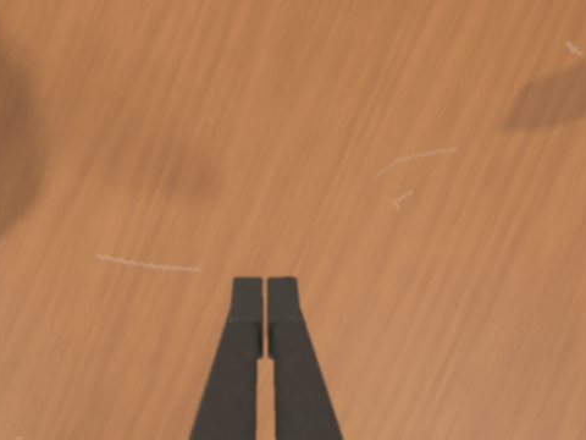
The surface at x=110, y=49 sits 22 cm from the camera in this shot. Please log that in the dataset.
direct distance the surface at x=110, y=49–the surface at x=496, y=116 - 16 cm
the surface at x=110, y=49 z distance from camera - 22 cm
